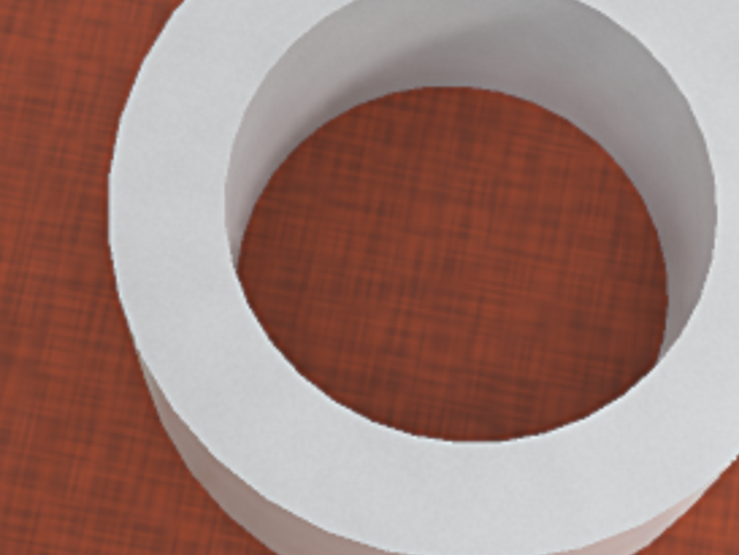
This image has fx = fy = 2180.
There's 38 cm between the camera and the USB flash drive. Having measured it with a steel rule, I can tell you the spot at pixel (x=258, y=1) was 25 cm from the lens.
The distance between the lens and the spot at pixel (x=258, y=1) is 25 cm.
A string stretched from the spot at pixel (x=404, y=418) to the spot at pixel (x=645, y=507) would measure 4.6 cm.
